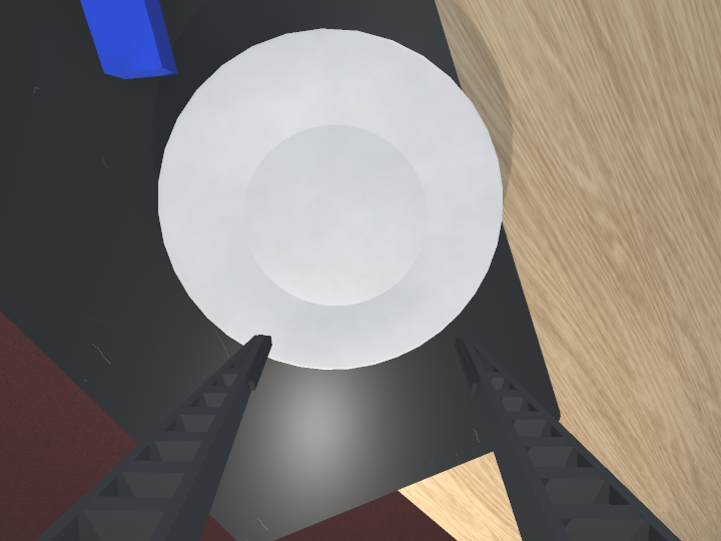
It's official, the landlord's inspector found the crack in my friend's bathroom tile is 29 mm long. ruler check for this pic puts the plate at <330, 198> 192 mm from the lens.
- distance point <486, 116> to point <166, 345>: 236 mm.
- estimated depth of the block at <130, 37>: 146 mm.
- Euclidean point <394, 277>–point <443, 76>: 110 mm.
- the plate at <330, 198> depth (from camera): 192 mm.
